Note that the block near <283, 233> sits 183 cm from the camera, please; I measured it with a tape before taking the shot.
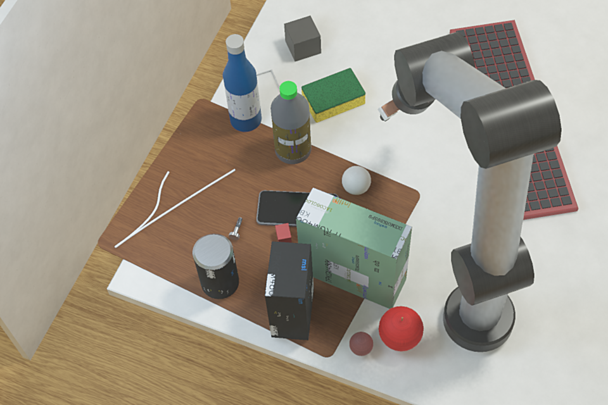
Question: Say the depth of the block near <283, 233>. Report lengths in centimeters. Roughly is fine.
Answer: 183 cm

